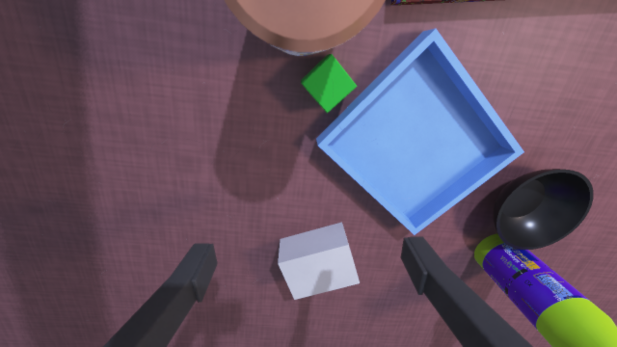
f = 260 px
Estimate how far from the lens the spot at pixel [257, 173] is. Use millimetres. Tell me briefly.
The spot at pixel [257, 173] sits 247mm from the camera.

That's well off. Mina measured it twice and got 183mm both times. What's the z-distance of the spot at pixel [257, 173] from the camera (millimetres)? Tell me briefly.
The camera depth at the spot at pixel [257, 173] is 183mm.

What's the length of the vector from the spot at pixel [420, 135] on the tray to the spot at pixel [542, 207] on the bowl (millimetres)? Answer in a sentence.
A straight line from the spot at pixel [420, 135] on the tray to the spot at pixel [542, 207] on the bowl would be 119mm long.

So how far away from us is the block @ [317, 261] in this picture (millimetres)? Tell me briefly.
The depth of the block @ [317, 261] is 182mm.

